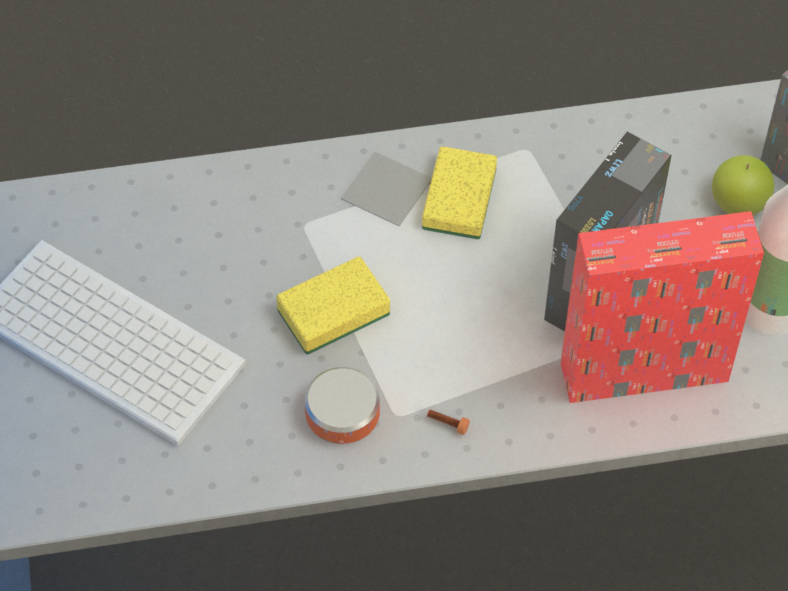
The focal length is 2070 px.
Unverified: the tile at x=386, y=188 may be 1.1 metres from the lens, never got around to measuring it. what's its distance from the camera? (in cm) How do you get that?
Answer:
Physical size ≈ 8.1 cm
Endpoints: (357, 175), (415, 202)
Size in the image = √((415 − 357)² + (202 − 175)²) = 64 px
Distance from the camera = focal length × physical size ÷ size in the image = 2070 × 8.1 ÷ 64 = 262.0 cm
